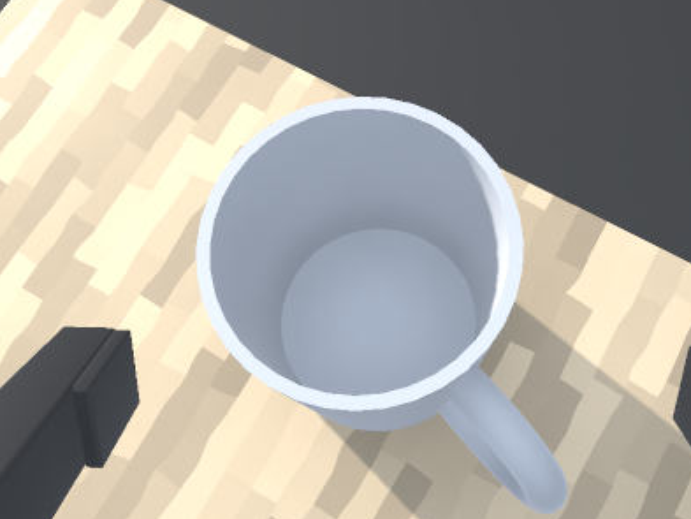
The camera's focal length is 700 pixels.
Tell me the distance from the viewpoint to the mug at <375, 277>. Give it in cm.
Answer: 23.2
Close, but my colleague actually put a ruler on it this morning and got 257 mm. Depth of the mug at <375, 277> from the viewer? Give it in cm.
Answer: 25.7
